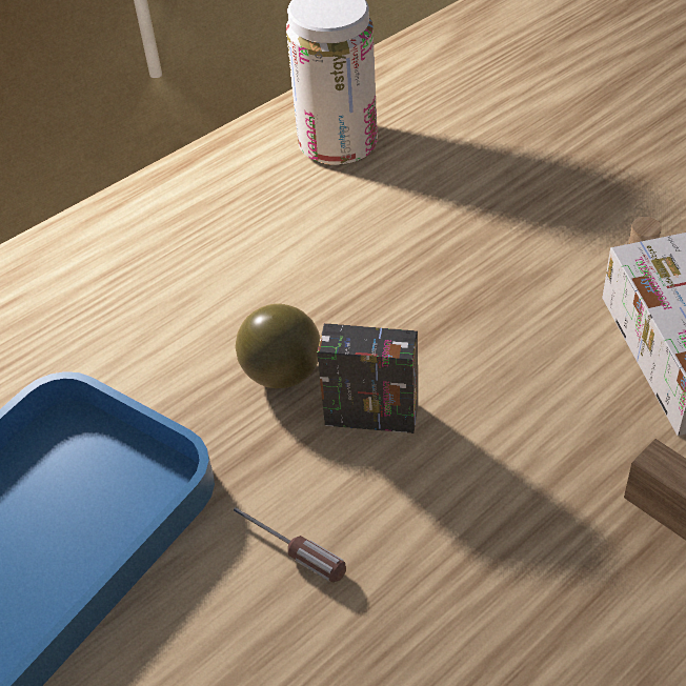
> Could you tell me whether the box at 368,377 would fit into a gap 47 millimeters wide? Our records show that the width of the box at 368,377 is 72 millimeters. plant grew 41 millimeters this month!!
No.
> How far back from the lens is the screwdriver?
793 millimeters.
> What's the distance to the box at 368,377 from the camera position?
838 millimeters.
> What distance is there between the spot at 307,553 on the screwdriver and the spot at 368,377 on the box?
136 millimeters.
